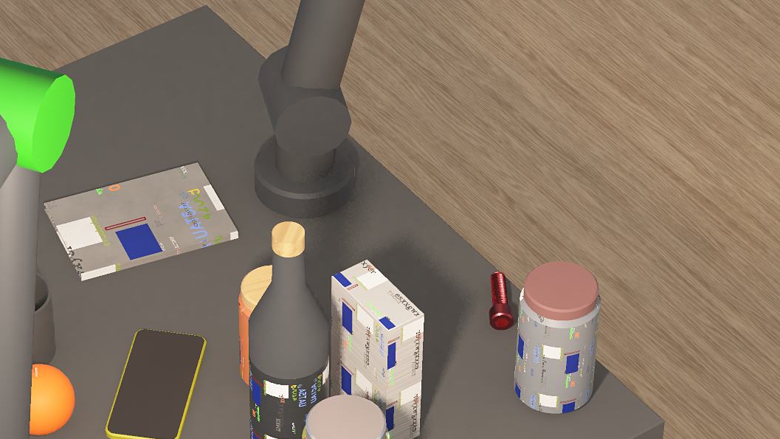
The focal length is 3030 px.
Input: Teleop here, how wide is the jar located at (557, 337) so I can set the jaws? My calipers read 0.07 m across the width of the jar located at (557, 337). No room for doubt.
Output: 0.07 m
